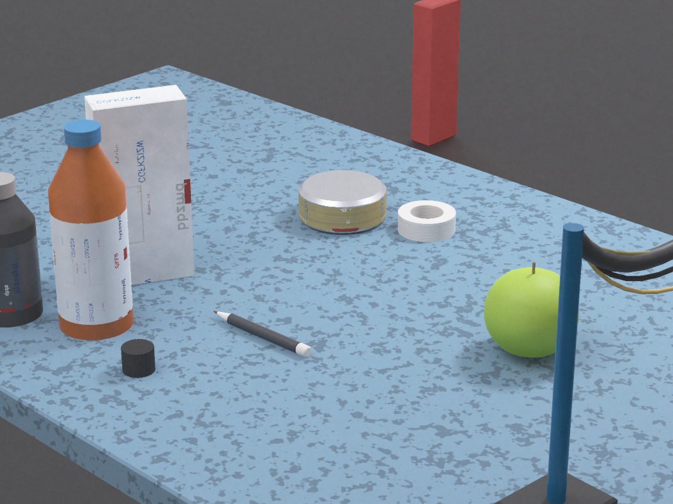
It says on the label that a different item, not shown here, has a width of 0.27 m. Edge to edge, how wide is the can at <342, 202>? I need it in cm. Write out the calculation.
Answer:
Distance ≈ 160.0 cm
Edge pixels: (298, 202), (385, 202)
Span in pixels = 385 − 298 = 87 px
Focal length ≈ 1670 px
True span = distance × span in pixels / focal length = 160.0 × 87 / 1670 = 8.3 cm
